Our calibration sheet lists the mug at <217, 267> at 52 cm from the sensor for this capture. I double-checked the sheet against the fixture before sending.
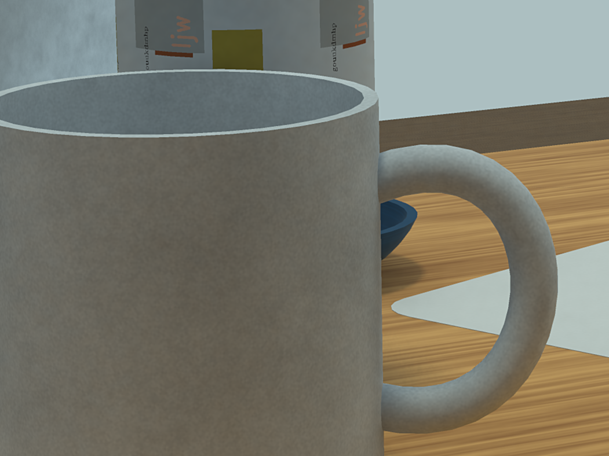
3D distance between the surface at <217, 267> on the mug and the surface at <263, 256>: 0.9 cm
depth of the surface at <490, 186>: 55.1 cm
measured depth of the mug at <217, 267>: 52 cm
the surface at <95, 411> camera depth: 52.8 cm
